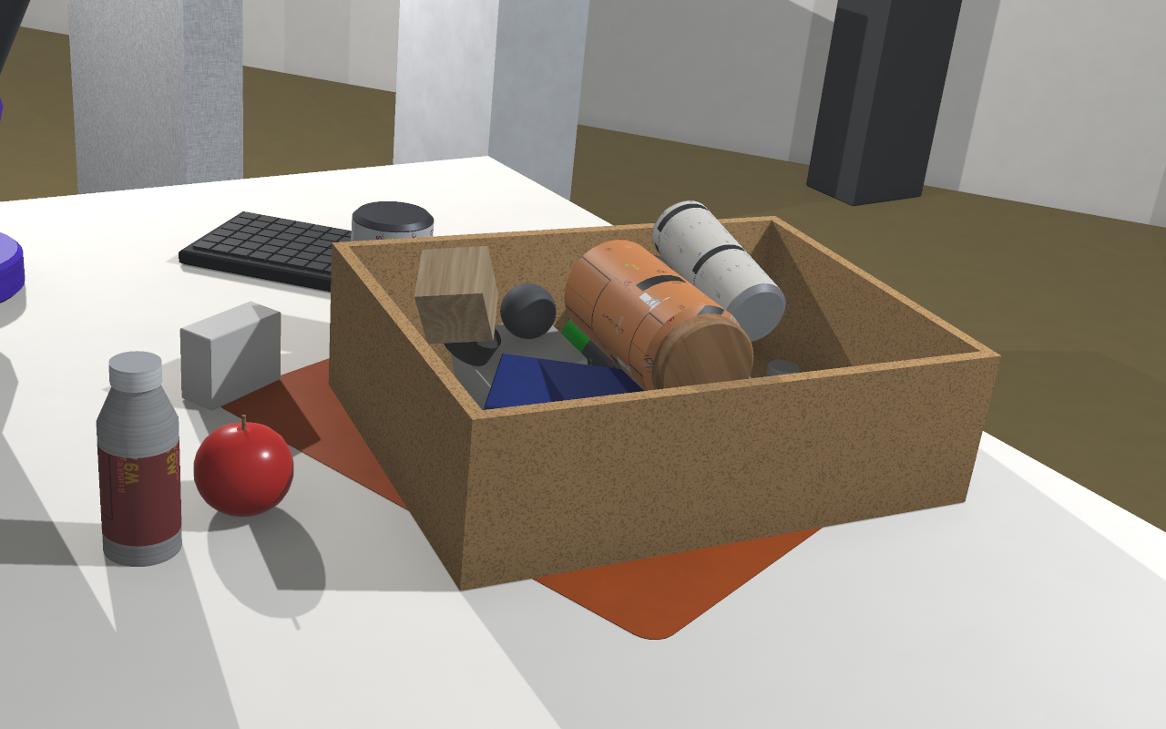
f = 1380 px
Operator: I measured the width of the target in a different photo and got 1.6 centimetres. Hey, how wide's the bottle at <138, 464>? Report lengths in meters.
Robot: 0.046
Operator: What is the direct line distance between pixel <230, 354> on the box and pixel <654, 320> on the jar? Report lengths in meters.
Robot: 0.337
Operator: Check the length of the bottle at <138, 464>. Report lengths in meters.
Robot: 0.134
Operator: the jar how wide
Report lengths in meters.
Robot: 0.075
